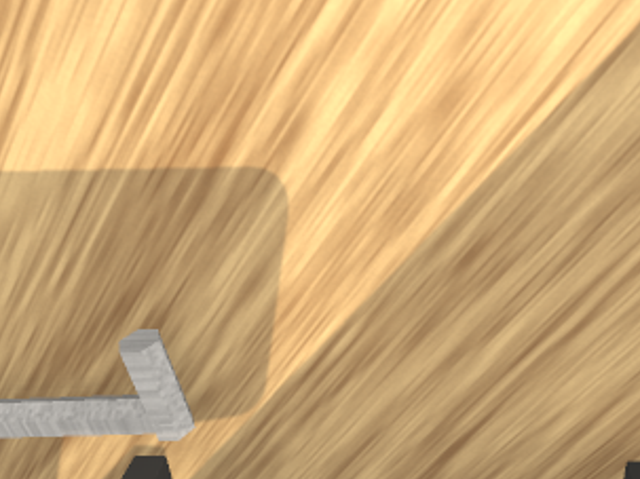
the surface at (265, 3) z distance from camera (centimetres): 10
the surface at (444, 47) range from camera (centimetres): 9
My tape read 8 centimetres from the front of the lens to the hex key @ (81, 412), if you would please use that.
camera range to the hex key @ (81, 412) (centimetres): 8
